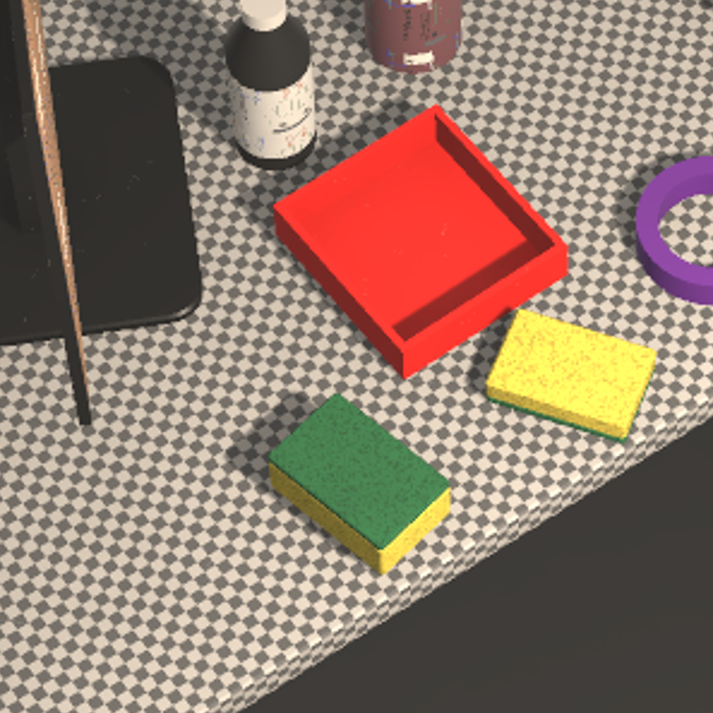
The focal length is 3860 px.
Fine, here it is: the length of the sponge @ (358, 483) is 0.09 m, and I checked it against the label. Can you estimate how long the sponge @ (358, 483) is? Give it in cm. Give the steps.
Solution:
Real size ≈ 9.0 cm (as stated)
There's nothing to calculate: the length is 9.0 cm.
